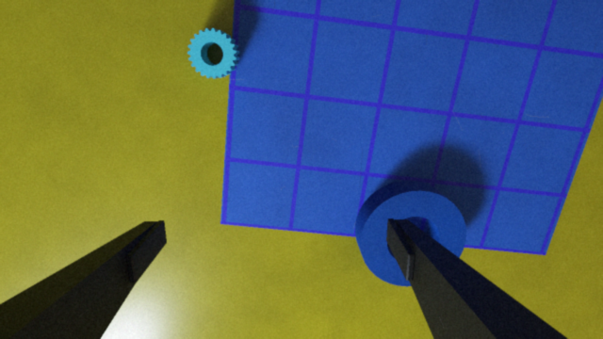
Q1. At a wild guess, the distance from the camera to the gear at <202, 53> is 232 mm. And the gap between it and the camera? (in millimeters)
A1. 188 mm

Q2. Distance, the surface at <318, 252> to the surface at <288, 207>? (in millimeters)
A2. 39 mm

